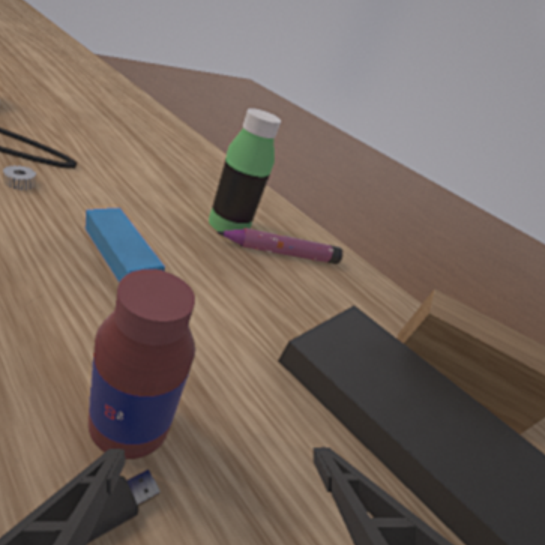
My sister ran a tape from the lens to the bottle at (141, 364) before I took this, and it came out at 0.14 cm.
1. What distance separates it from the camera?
0.14 cm can't be right. It looks like about 0.138 metres.
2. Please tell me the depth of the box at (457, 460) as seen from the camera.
around 0.223 metres
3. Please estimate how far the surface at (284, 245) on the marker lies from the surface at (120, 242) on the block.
around 0.158 metres
